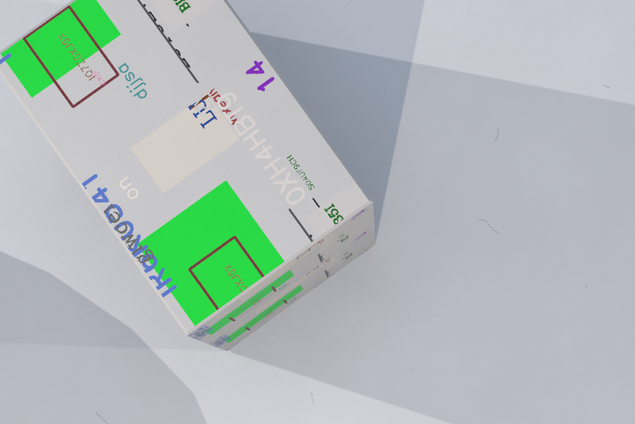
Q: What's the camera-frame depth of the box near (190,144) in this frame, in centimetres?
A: 61.7 cm
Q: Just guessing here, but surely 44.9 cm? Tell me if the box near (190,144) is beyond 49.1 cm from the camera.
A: Yes
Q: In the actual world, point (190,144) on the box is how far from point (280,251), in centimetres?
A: 3.8 cm
